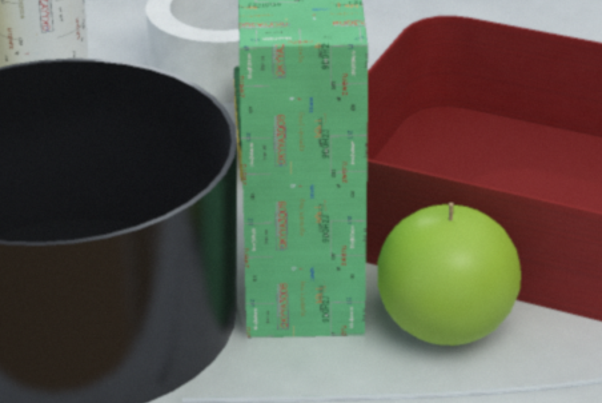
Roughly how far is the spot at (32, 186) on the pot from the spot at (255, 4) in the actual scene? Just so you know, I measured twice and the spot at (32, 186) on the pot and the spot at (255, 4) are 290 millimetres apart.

290 millimetres

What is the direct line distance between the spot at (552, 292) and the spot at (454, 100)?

304 millimetres

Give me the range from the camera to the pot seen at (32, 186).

1518 millimetres

